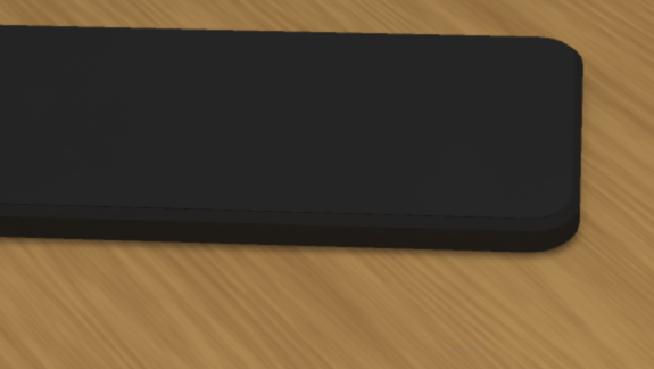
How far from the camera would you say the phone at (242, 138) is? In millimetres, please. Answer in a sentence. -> Along the camera's viewing axis, the phone at (242, 138) is 506 mm out.
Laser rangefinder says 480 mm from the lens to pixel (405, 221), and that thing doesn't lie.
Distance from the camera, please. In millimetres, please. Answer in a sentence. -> The distance from the camera to pixel (405, 221) is 480 mm.
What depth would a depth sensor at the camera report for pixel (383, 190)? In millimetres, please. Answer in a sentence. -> The range from the camera to pixel (383, 190) is 487 mm.
